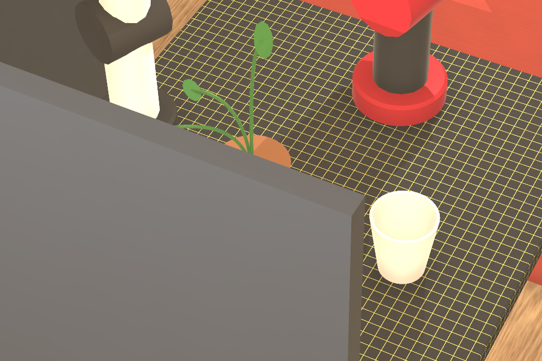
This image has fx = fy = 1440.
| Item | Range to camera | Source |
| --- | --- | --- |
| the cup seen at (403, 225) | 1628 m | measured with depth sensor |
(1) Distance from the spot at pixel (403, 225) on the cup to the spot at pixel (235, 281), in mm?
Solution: Straight line: 640 millimeters.
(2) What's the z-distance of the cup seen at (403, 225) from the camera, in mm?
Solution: 1628 m can't be right. It looks like about 1628 millimeters.
